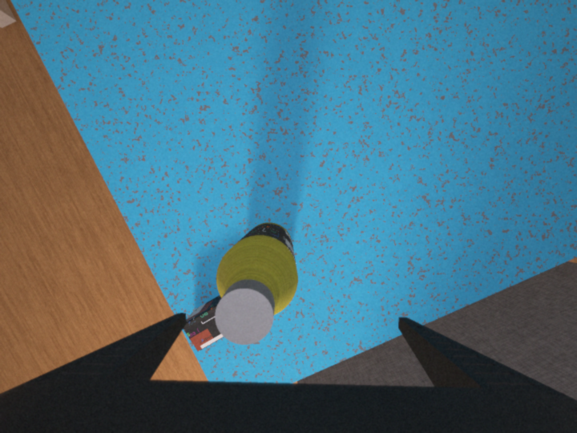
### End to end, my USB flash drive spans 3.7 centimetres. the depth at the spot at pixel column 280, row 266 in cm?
15

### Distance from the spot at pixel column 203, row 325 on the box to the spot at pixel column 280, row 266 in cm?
16.6

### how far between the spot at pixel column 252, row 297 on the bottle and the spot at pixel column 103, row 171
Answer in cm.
28.8

